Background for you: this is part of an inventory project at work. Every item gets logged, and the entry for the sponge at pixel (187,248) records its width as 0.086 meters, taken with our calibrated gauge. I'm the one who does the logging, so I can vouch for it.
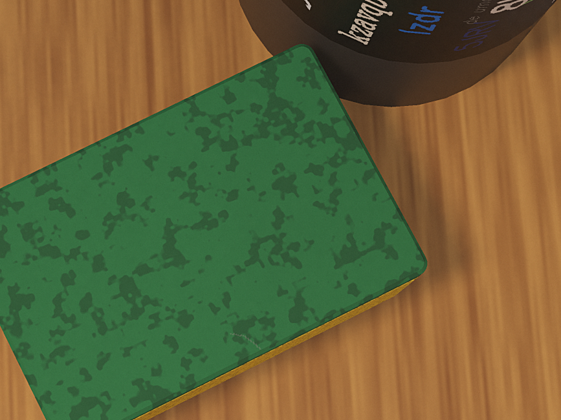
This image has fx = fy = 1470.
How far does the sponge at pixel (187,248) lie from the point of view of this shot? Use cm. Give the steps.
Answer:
Real span = 8.6 cm (as stated)
Opposite edges: (129, 126), (250, 367)
Apparent span = sqrt((250 - 129)^2 + (367 - 126)^2) = 270 px
Distance from the camera = focal length * real span / apparent span = 1470 * 8.6 / 270 = 46.8 cm
